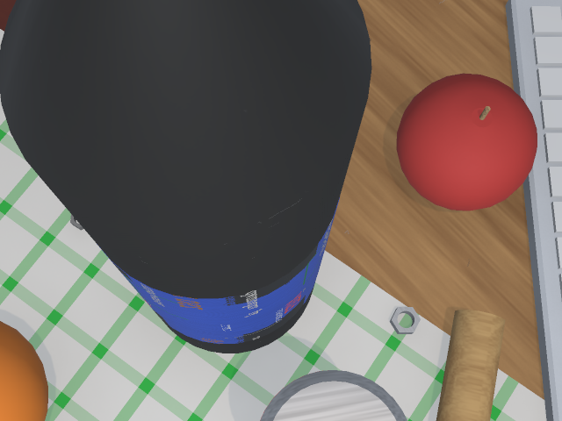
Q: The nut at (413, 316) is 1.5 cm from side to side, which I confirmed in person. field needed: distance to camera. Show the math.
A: Actual size ≈ 1.5 cm (as stated)
Edge pixels: (390, 320), (419, 320)
Size in pixels = 419 − 390 = 29 px
Focal length ≈ 790 px
Depth = focal length × actual size / size in pixels = 790 × 1.5 / 29 = 40.9 cm
